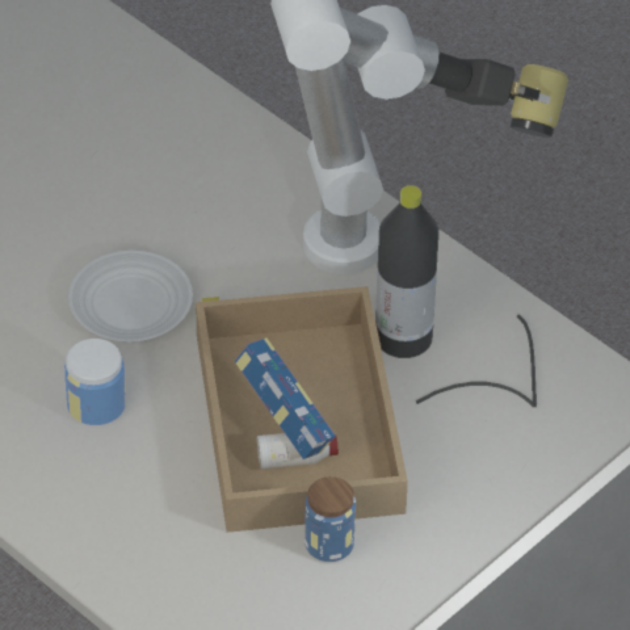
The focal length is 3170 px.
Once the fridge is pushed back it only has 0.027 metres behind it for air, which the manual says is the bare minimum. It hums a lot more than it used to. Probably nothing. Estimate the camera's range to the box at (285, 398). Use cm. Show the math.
Physical size ~ 5.5 cm
Endpoints: (269, 409), (300, 387)
Size in pixels = sqrt((300 - 269)**2 + (409 - 387)**2) = 38 px
Distance from the camera = focal length * physical size / size in pixels = 3170 * 5.5 / 38 = 458.8 cm
